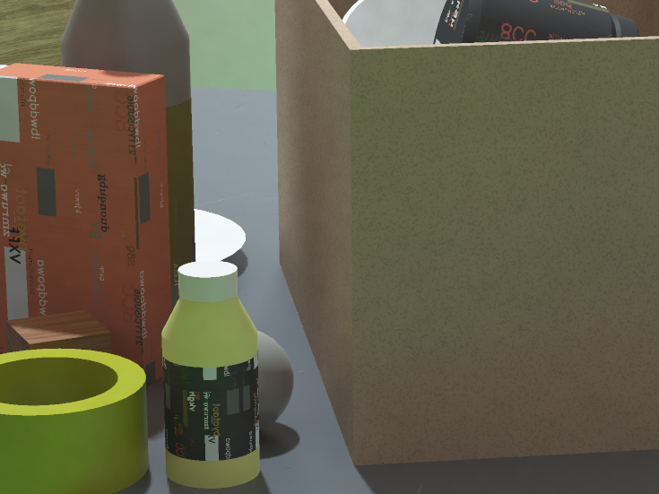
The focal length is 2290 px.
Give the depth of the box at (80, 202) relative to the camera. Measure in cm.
Estimated at 130 cm.
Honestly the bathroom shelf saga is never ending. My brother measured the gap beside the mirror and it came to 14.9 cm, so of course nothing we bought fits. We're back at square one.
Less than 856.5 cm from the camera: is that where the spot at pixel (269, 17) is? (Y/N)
Y
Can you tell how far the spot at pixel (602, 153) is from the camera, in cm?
Approximately 116.7 cm.
